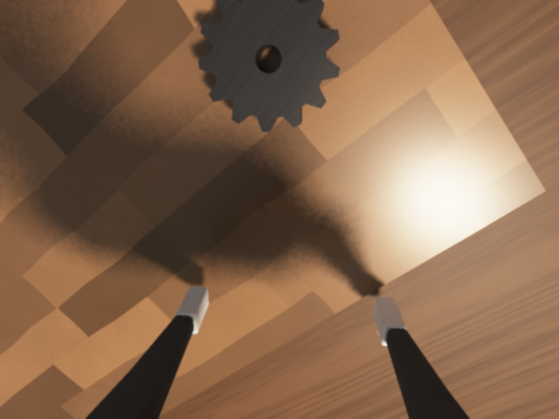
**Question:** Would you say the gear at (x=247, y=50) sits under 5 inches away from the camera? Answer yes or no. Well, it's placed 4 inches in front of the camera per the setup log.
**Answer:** yes

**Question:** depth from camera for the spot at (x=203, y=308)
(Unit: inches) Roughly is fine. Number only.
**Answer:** 5

